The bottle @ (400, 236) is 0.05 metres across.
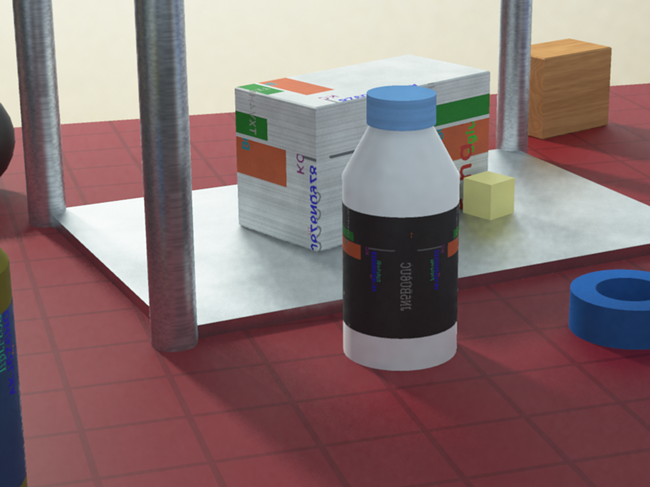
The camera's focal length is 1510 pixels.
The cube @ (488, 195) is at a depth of 0.84 metres.
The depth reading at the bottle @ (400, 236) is 0.64 metres.
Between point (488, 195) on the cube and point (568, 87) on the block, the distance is 0.23 metres.
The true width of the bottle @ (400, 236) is 0.05 metres.
